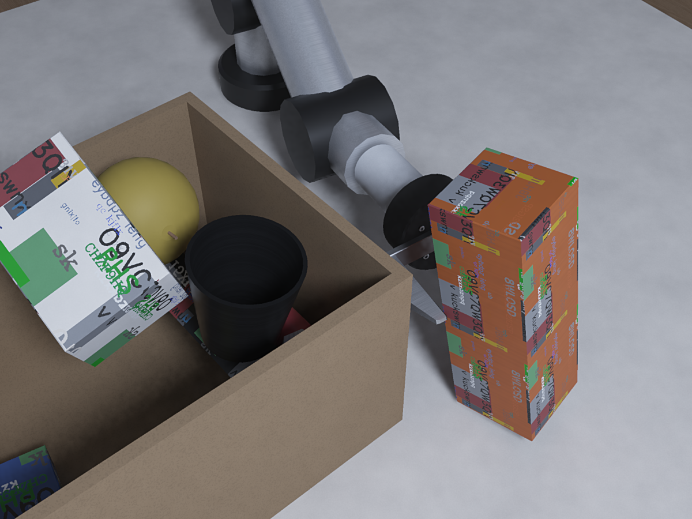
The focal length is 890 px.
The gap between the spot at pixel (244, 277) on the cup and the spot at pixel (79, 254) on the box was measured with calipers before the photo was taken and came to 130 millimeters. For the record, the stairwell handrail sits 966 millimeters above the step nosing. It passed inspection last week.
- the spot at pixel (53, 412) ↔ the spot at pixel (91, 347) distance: 178 millimeters
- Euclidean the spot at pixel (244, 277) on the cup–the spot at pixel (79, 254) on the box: 130 millimeters
